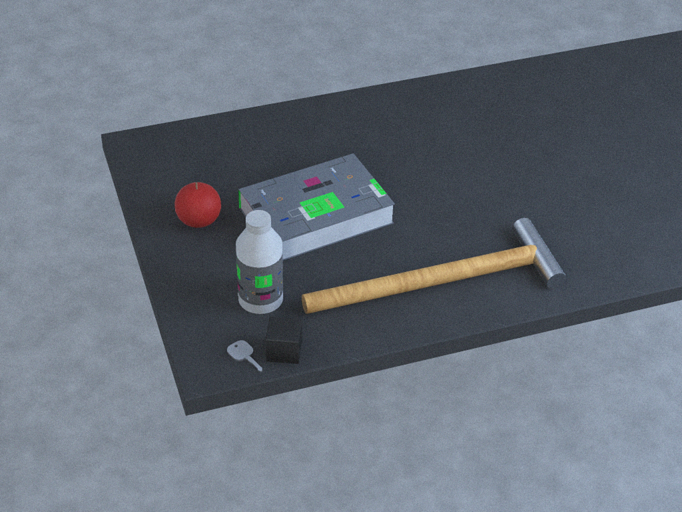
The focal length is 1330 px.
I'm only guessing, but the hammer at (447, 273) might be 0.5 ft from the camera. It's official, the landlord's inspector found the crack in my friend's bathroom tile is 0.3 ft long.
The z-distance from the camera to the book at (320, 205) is 5.8 ft.
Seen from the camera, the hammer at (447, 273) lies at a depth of 5.5 ft.
